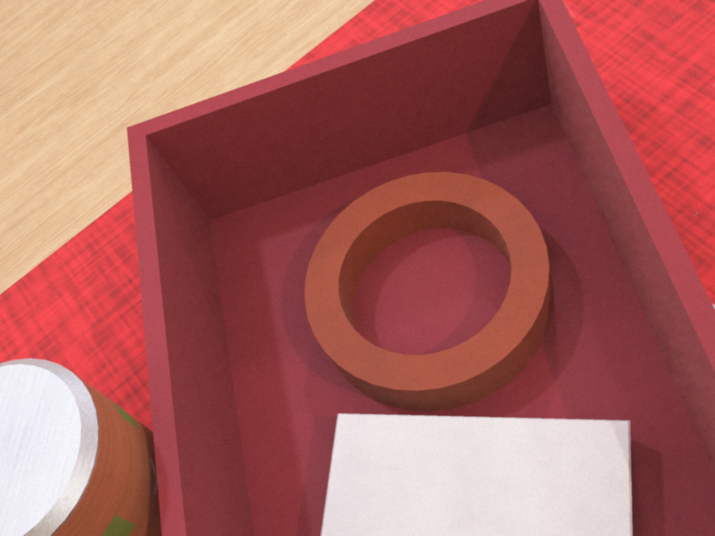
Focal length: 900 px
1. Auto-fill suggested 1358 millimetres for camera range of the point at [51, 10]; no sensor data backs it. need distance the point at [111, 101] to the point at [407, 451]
around 1310 millimetres
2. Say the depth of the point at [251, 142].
around 424 millimetres
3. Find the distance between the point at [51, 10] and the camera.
around 1705 millimetres
